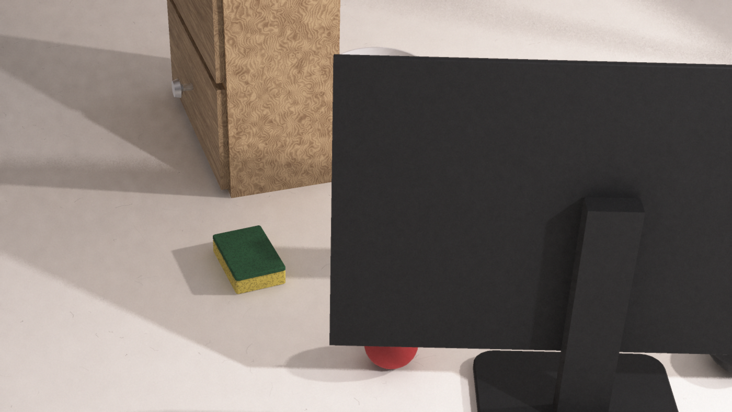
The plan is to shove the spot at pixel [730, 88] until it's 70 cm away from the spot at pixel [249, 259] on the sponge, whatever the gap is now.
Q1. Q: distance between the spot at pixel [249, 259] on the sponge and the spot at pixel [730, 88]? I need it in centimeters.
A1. 64.4

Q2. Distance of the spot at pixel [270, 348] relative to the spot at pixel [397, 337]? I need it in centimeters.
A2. 19.5

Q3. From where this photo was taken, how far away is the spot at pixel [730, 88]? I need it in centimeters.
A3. 110.4

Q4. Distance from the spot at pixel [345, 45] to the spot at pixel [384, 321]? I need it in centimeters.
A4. 91.4

